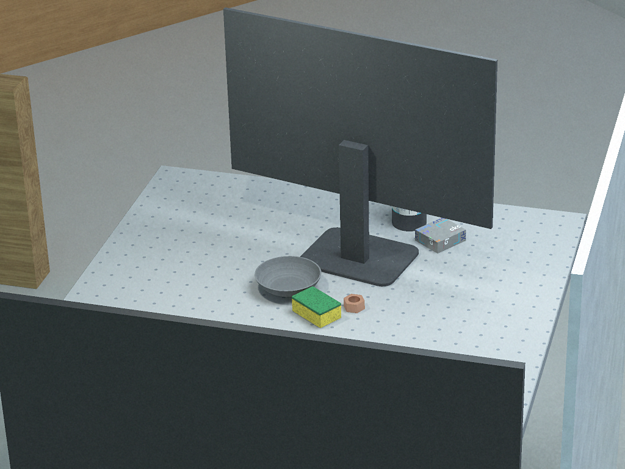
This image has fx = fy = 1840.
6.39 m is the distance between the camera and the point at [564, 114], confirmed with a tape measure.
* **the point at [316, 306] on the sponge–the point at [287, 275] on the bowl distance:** 0.18 m
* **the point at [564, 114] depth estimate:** 6.39 m
